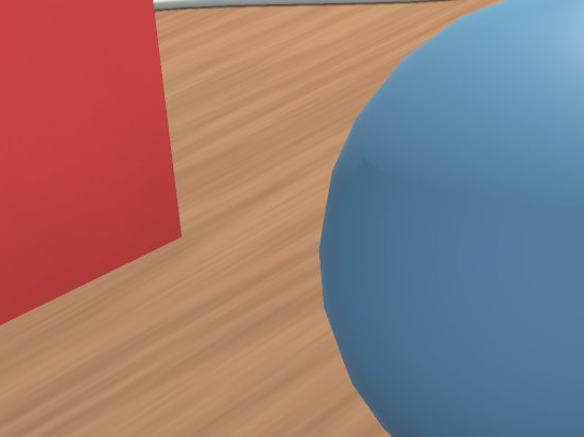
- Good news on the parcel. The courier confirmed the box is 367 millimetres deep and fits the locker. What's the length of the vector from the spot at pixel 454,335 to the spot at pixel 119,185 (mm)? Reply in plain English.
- Close to 137 millimetres.
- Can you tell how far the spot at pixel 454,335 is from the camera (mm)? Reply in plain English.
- Looks like 209 millimetres.
